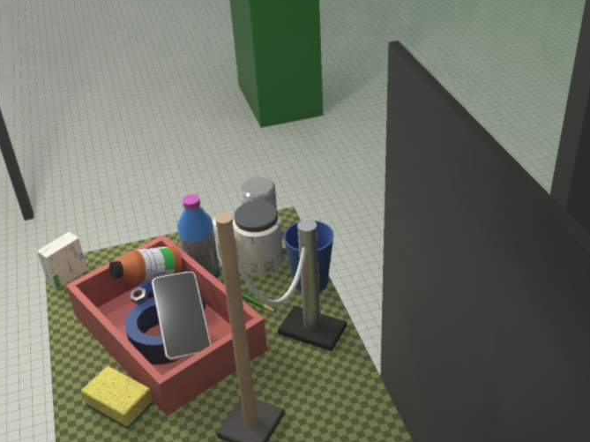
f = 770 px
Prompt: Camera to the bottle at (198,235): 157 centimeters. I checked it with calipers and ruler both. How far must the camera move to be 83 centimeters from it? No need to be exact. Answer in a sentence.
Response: Going by the figure you gave, it's 74 centimeters.

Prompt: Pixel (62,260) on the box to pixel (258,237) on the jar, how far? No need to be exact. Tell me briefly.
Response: 43 centimeters

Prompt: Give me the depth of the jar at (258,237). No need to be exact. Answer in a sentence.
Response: The depth is 159 centimeters.

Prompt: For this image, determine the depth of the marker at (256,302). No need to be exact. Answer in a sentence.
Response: The camera is 159 centimeters from the marker at (256,302).

